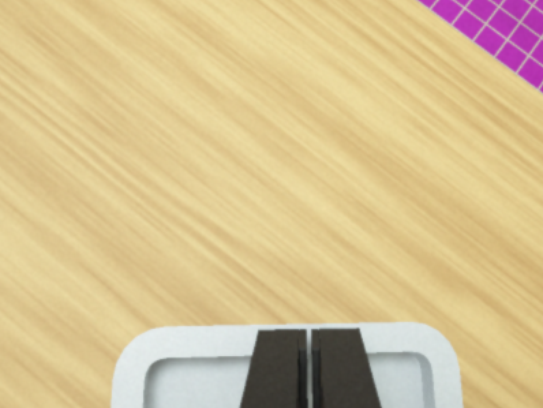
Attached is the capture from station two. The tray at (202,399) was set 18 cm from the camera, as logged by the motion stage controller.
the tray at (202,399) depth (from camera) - 18 cm
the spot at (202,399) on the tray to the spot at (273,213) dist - 5.7 cm
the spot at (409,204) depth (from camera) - 20.1 cm
